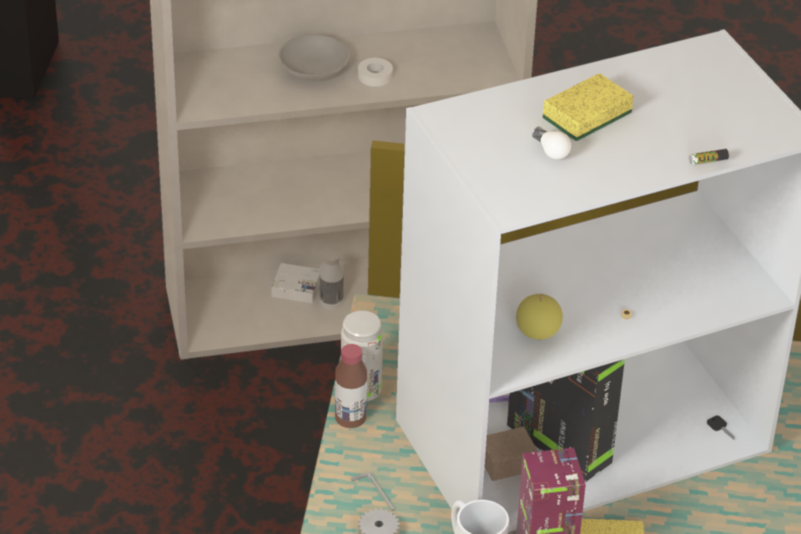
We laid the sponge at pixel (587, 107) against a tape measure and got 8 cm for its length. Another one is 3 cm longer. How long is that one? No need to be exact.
11 cm

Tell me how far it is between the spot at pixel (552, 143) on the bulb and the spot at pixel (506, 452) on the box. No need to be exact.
around 41 cm

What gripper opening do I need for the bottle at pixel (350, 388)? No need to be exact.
around 3 cm

